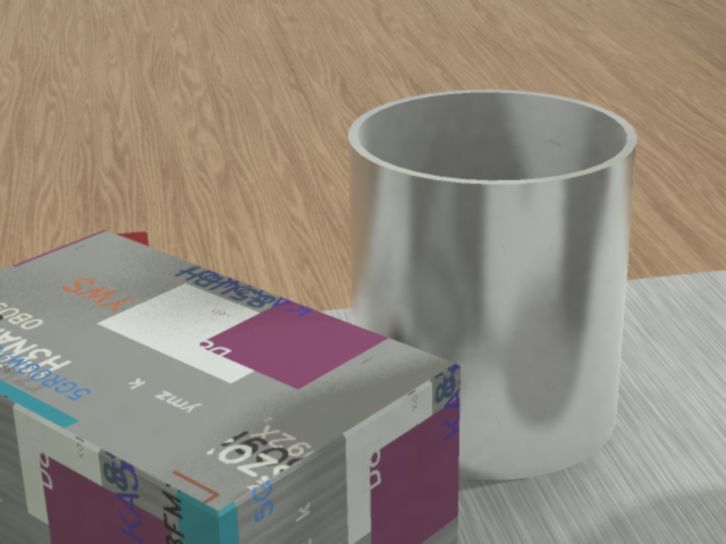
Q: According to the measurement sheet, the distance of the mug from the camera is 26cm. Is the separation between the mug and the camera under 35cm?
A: yes
